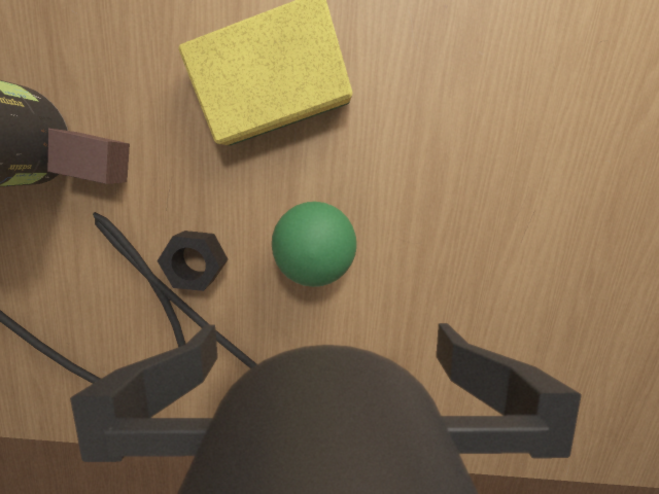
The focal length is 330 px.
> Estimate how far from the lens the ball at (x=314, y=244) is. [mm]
~194 millimeters
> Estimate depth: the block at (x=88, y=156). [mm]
~213 millimeters
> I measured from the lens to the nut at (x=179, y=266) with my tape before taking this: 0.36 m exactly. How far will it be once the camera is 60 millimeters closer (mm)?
300 millimeters
